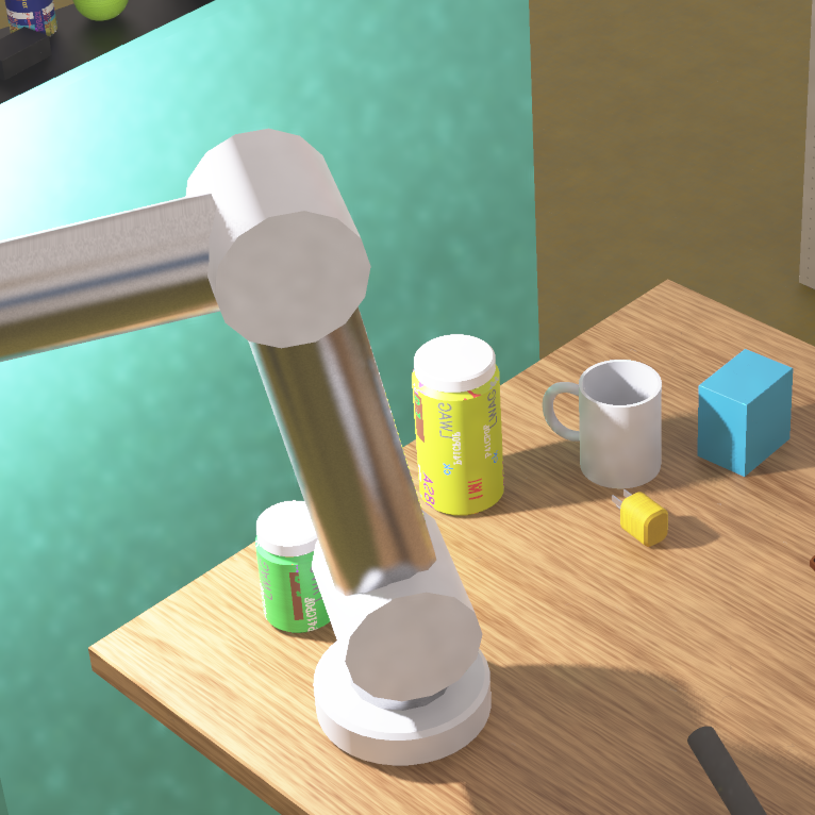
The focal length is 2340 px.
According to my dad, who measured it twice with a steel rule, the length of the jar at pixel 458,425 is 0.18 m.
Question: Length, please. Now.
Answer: 0.18 m

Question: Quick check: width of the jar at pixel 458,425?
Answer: 0.08 m

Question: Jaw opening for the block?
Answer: 0.1 m

